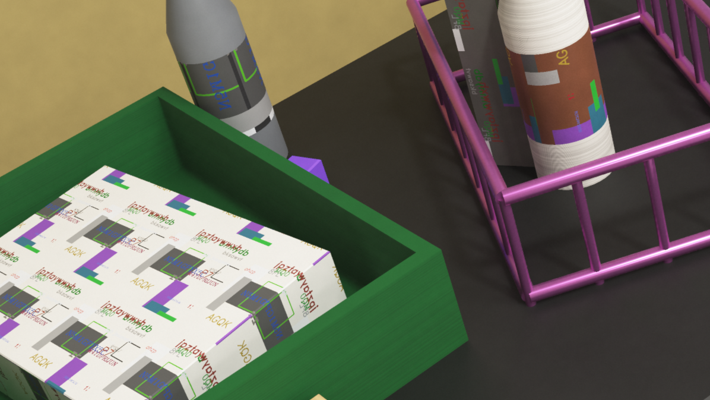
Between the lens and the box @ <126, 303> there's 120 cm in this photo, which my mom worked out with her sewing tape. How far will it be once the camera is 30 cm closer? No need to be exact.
90 cm

